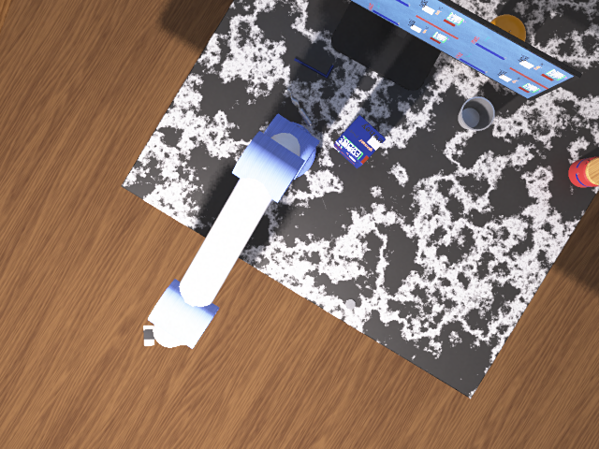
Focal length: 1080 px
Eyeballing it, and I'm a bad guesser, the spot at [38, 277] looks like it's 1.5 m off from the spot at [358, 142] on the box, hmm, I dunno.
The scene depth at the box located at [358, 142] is 2.08 m.
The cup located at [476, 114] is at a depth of 2.3 m.
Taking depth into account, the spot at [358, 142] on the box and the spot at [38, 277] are 1.31 m apart.
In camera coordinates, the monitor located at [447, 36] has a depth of 2 m.
